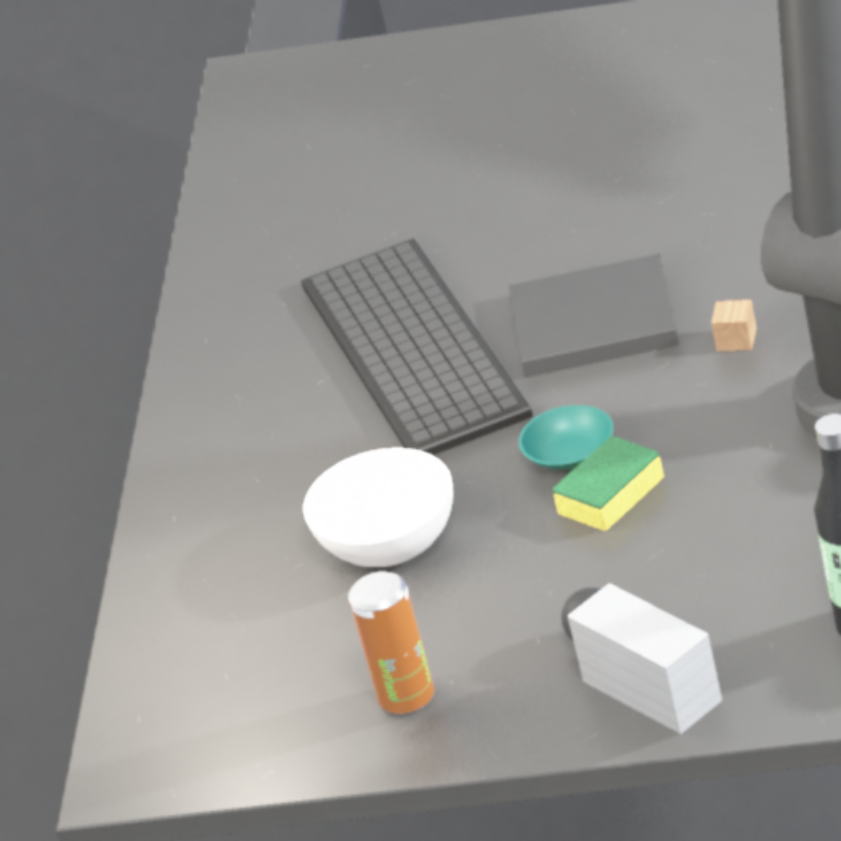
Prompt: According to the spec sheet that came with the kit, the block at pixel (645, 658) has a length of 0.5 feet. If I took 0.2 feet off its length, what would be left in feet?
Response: 0.3 feet

